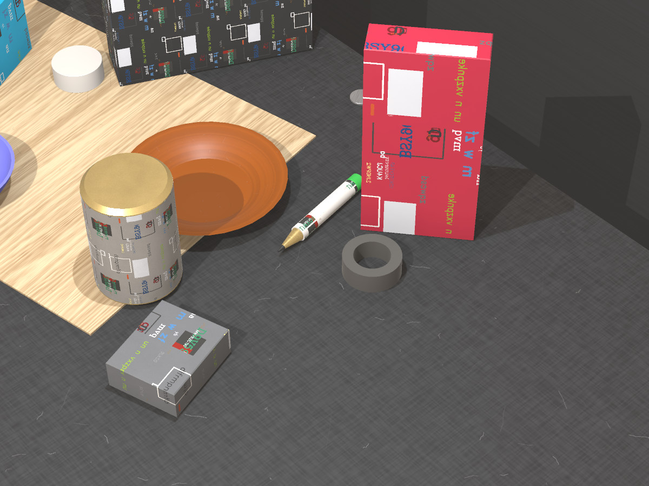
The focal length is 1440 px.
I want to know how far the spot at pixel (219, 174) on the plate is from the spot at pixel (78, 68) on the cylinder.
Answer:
19.5 centimeters
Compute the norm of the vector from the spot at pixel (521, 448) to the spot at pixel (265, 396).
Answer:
20.3 centimeters
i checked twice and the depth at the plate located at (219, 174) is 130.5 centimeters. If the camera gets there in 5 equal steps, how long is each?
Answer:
26.1 centimeters
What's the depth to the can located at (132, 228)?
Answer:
113.1 centimeters
